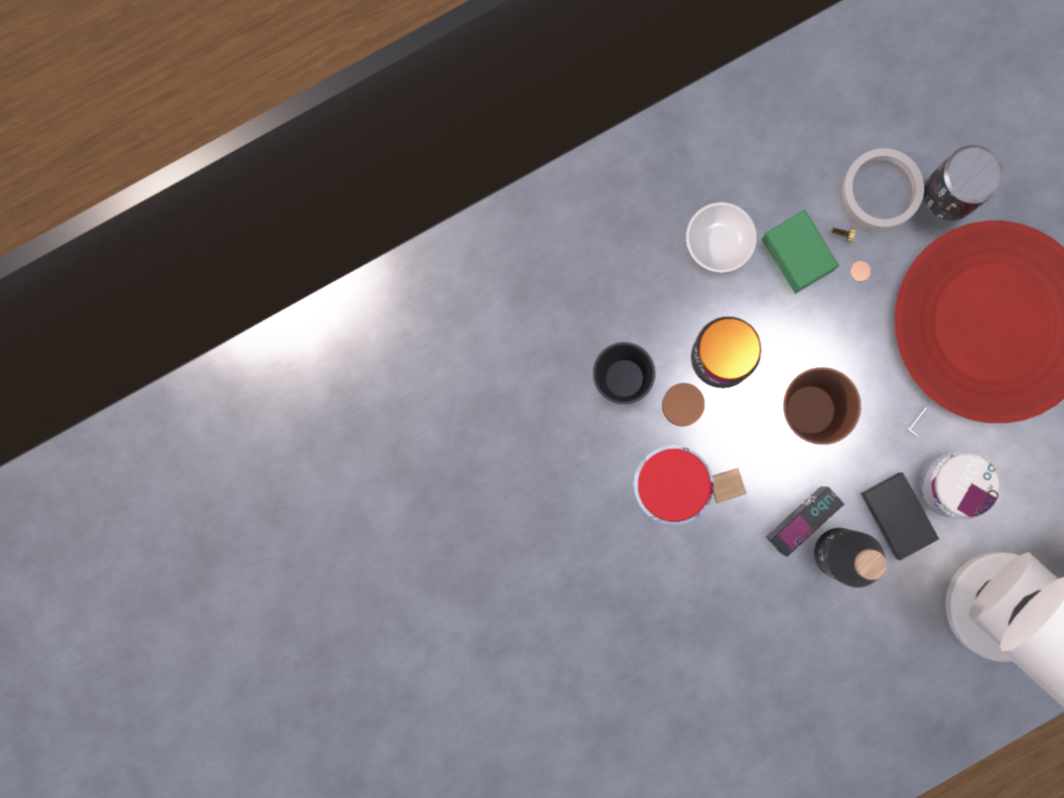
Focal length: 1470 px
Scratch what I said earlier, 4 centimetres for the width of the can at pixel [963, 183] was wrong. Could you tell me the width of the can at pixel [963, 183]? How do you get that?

Distance ≈ 163.6 cm
Edge pixels: (943, 161), (981, 203)
Size in the image = √((981 − 943)² + (203 − 161)²) = 57 px
True size = distance × size in the image ÷ focal length = 163.6 × 57 ÷ 1470 = 6.3 cm
